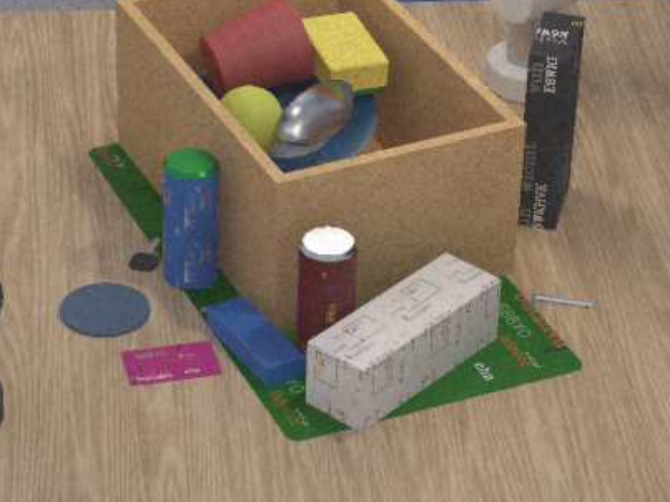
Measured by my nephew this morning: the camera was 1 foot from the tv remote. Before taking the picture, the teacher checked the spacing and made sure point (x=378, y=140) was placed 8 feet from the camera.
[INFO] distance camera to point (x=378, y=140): 8 feet.
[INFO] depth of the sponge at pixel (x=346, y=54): 8 feet.
